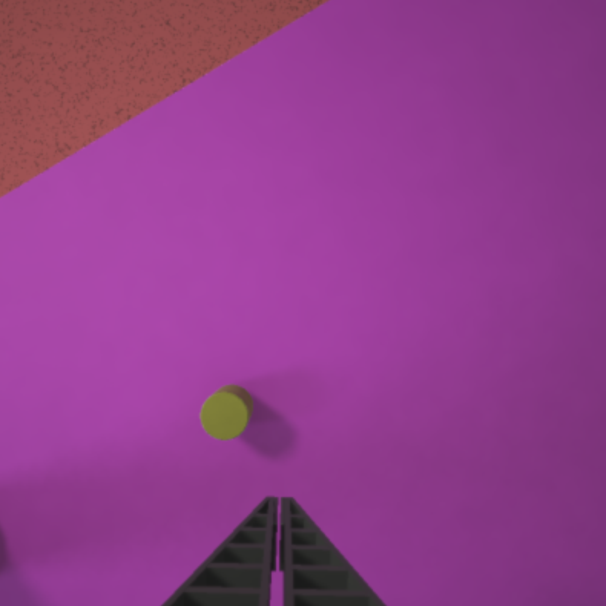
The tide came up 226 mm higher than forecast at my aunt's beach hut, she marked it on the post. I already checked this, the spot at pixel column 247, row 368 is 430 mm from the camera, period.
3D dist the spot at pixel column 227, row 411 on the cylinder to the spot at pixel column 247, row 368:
65 mm
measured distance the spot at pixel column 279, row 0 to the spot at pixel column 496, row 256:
1586 mm
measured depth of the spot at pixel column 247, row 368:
430 mm
